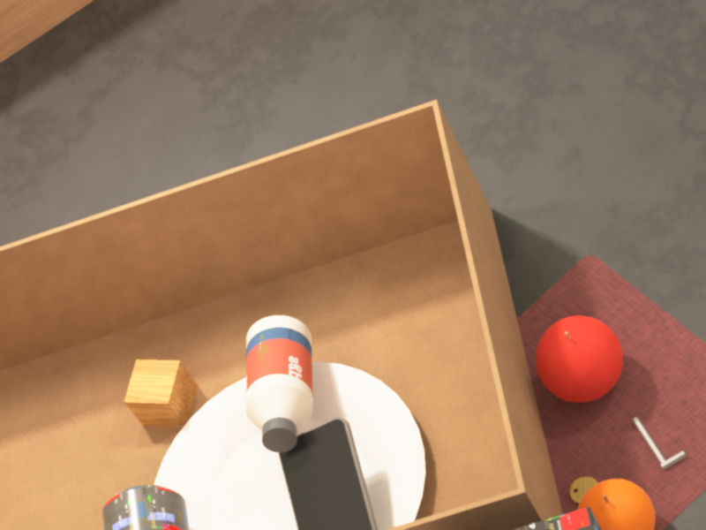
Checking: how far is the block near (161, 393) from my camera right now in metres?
~2.28 meters.
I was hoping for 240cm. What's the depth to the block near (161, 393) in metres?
~2.28 meters.
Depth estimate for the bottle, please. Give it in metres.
~2.19 meters.
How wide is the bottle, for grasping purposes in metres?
~0.06 meters.
